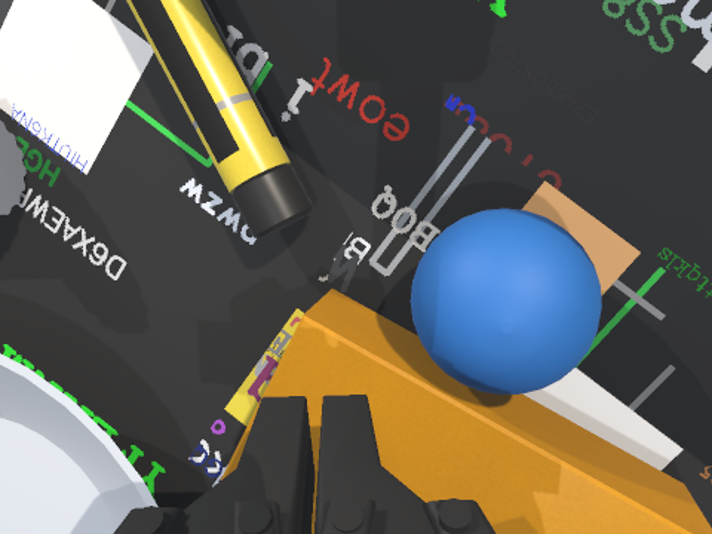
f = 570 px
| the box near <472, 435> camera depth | 4.8 inches. |
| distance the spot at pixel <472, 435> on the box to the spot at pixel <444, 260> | 1.6 inches. |
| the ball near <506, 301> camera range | 4.1 inches. |
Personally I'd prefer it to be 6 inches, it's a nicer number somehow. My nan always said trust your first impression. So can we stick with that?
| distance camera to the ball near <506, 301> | 4.1 inches. |
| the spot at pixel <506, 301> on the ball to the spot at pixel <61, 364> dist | 5.5 inches. |
